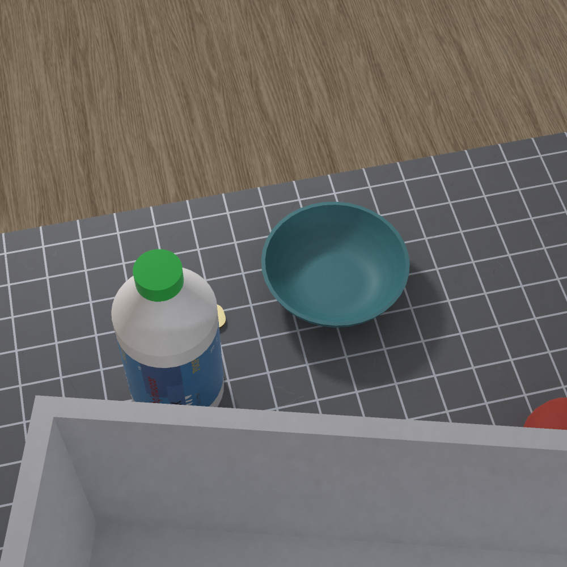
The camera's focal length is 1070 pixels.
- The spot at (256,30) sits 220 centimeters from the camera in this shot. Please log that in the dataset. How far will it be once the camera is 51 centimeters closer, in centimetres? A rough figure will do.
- 169 centimeters.
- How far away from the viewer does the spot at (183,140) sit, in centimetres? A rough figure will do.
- Approx. 204 centimeters.
